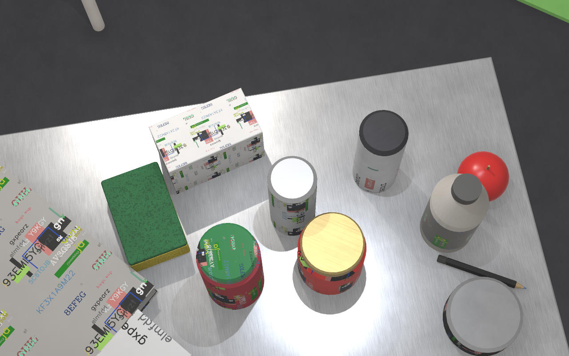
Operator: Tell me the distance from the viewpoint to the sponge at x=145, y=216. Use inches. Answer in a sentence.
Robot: The range from the camera to the sponge at x=145, y=216 is 42.8 inches.
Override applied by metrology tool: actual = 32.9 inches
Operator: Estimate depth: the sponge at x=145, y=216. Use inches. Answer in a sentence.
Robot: The sponge at x=145, y=216 sits 32.9 inches from the camera.
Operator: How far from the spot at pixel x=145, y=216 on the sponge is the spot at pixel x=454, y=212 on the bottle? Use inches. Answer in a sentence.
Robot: The segment joining the spot at pixel x=454, y=212 on the bottle and the spot at pixel x=145, y=216 on the sponge has a length of 10.6 inches.
